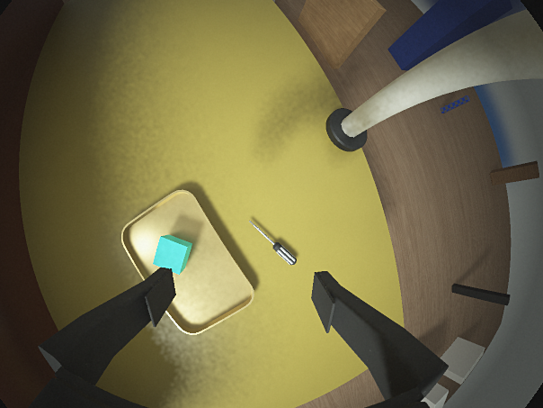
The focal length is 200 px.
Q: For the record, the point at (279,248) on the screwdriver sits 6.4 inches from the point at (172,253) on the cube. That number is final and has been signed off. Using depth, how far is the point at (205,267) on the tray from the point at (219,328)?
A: I get 4.5 inches.
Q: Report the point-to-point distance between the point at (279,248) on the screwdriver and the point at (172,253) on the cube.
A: It's 6.4 inches.
